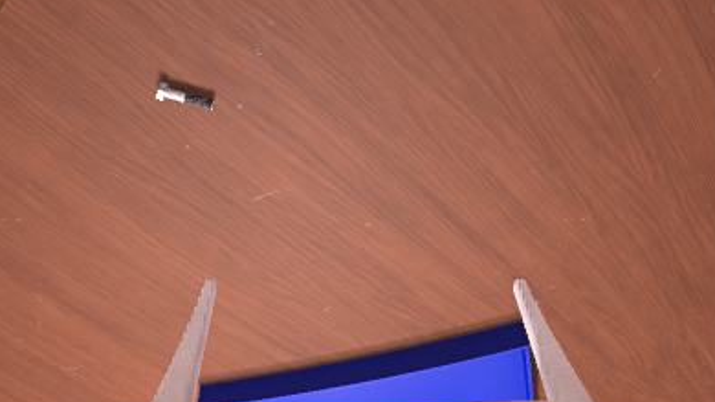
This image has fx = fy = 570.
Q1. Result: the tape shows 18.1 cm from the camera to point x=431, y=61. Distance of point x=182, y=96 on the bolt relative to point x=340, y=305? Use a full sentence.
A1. The 3D distance between point x=182, y=96 on the bolt and point x=340, y=305 comes to 11.9 cm.

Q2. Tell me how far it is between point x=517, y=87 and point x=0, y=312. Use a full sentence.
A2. As the crow flies, point x=517, y=87 to point x=0, y=312 is 26.8 cm.

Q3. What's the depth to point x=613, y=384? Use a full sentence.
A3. Along the camera's viewing axis, point x=613, y=384 is 30.8 cm out.

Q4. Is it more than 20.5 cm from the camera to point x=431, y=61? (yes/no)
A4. no

